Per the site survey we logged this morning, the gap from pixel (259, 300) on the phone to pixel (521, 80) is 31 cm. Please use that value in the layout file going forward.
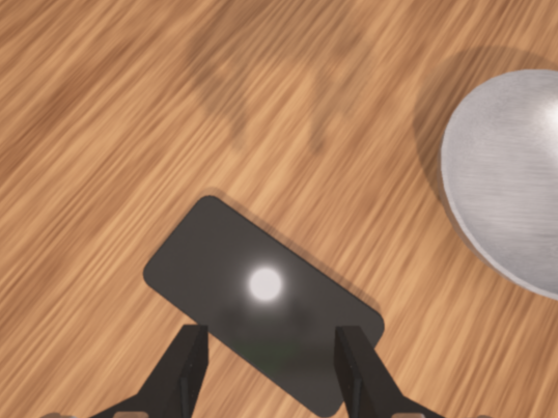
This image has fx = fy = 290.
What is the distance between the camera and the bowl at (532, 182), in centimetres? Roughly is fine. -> 29 cm
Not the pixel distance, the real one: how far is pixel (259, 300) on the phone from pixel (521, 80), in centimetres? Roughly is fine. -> 31 cm
